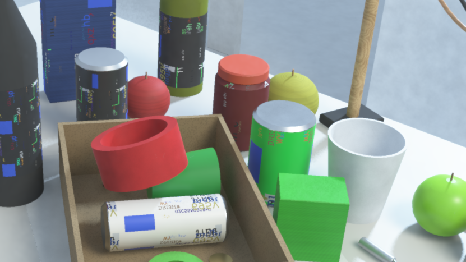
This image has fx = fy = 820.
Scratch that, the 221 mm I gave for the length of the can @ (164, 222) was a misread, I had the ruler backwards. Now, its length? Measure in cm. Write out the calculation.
Depth: about 87.0 cm
Edges: (101, 227), (229, 216)
Apparent size = sqrt((229 - 101)^2 + (227 - 216)^2) = 128 px
Physical size = depth * apparent size / focal length = 87.0 * 128 / 820 = 13.6 cm
